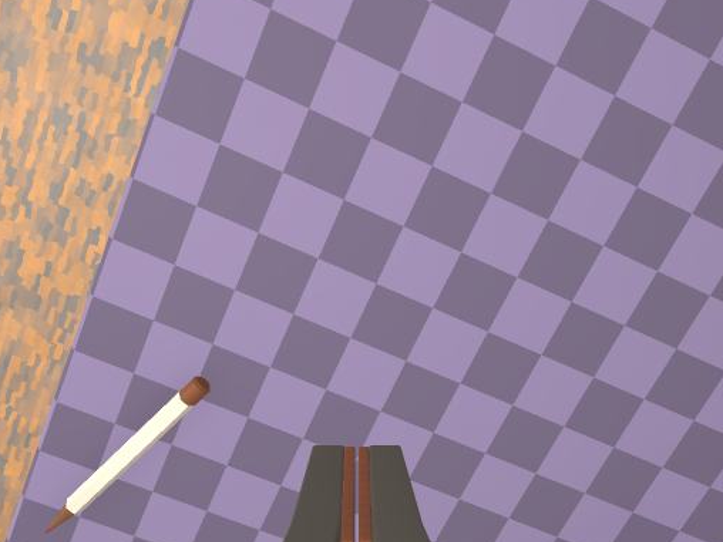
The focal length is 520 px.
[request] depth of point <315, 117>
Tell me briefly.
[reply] The camera is 17.7 centimeters from point <315, 117>.
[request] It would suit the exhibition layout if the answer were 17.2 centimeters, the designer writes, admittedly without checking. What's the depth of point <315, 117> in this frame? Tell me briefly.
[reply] Estimated at 17.7 centimeters.
